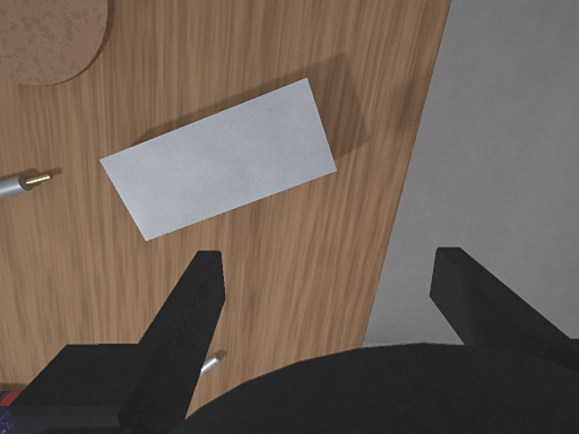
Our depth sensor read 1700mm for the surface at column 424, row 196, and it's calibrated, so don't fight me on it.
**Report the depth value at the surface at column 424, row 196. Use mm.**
1700mm

